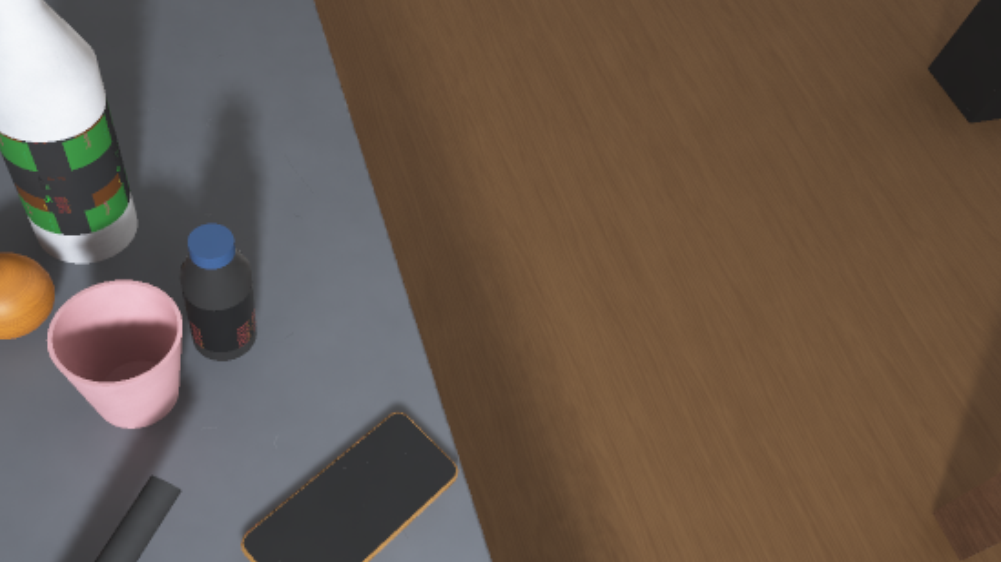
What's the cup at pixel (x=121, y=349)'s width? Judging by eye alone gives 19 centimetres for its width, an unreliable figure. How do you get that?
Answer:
Depth ≈ 62.4 cm
Opposite edges: (79, 294), (175, 400)
Apparent size = √((175 − 79)² + (400 − 294)²) = 143 px
Focal length ≈ 870 px
Real size = depth × apparent size ÷ focal length = 62.4 × 143 ÷ 870 = 10.3 cm
